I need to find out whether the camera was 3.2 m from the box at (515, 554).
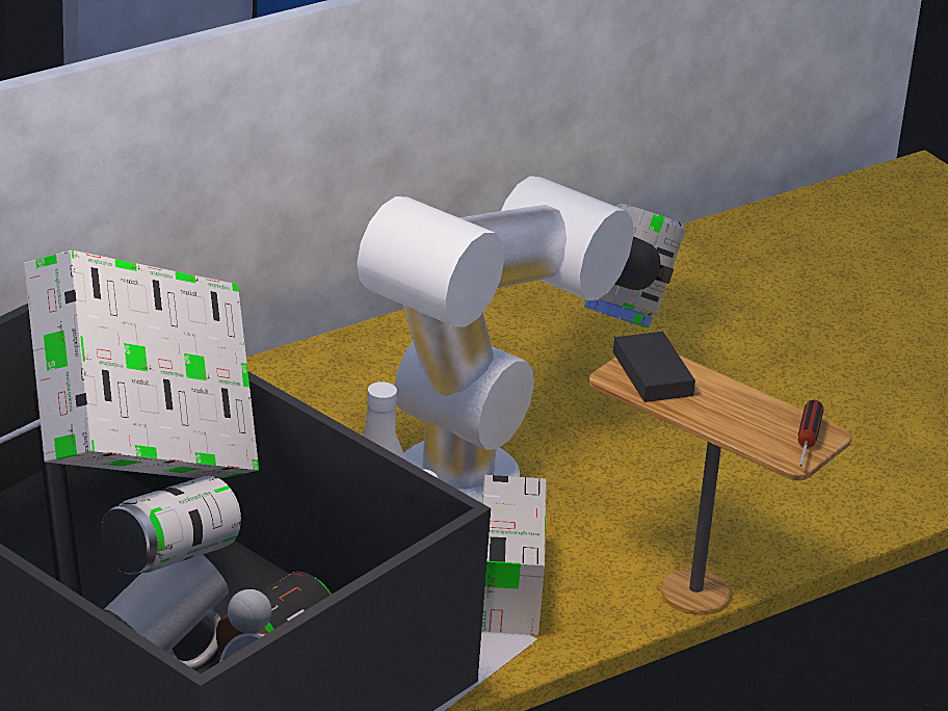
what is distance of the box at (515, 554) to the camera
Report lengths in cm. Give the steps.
Physical size ~ 5.8 cm
Opposite edges: (487, 554), (544, 555)
Size in pixels = sqrt((544 - 487)**2 + (555 - 554)**2) = 57 px
Focal length ~ 3030 px
Depth = focal length * physical size / size in pixels = 3030 * 5.8 / 57 = 308.3 cm
